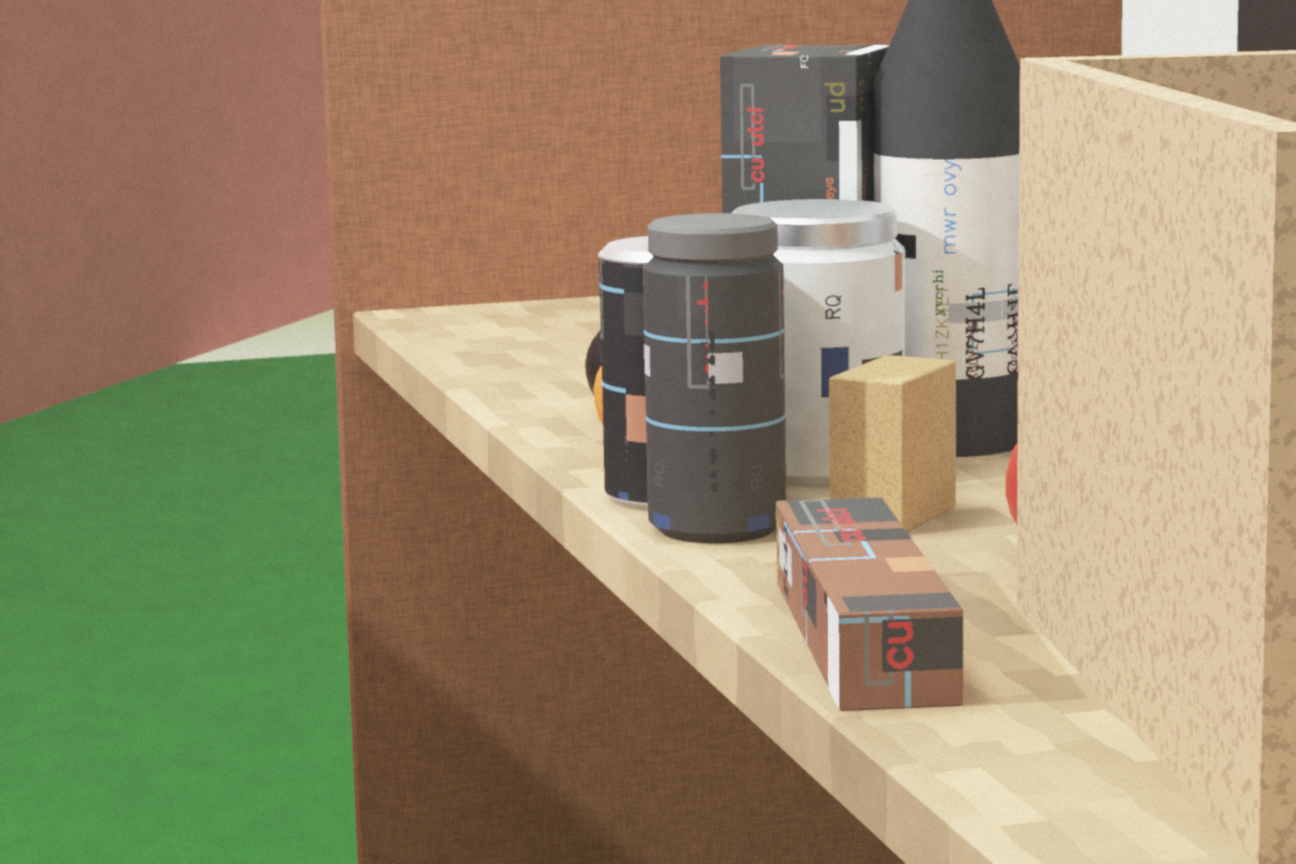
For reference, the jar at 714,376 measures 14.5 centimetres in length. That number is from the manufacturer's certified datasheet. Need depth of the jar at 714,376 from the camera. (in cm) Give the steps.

Actual span = 14.5 cm (given)
Edges: (712, 213), (716, 542)
Apparent span = √((716 - 712)² + (542 - 213)²) = 329 px
Focal length ≈ 2820 px
Depth = focal length · actual span / apparent span = 2820 · 14.5 / 329 = 124.3 cm
